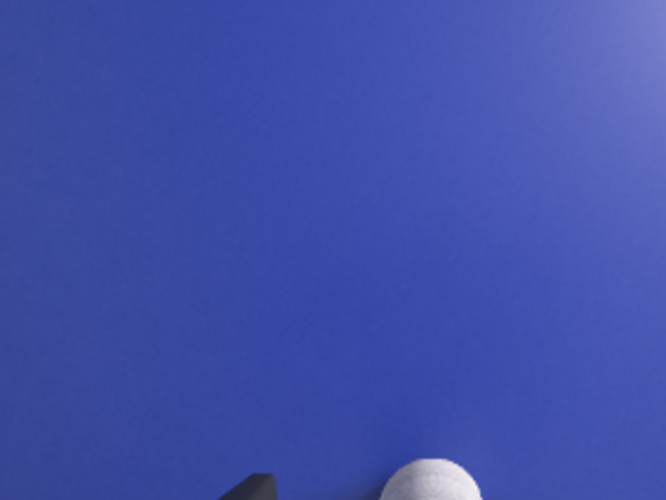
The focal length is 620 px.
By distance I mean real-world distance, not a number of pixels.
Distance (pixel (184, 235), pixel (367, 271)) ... 5.5 centimetres.
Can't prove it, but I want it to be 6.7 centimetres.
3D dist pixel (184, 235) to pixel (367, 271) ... 5.5 centimetres.
